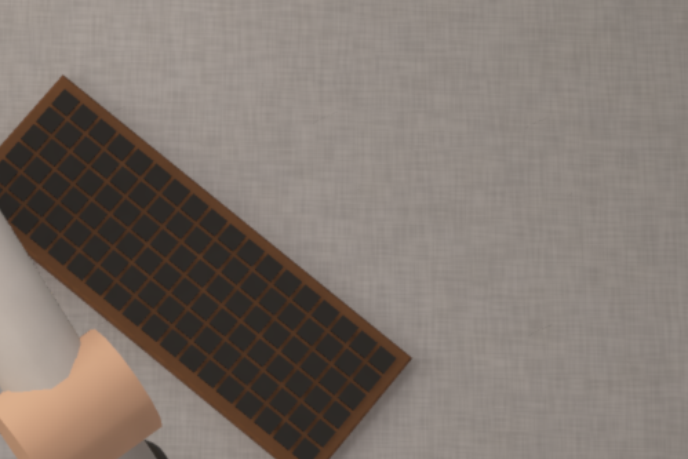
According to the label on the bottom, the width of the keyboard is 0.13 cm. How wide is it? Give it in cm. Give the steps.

0.13 cm can't be right, so I'll go by the picture.
Distance ≈ 189.9 cm
Edges: (132, 340), (235, 215)
Size in the image = √((235 - 132)² + (340 - 215)²) = 162 px
Focal length ≈ 2420 px
Real size = distance × size in the image / focal length = 189.9 × 162 / 2420 = 12.7 cm
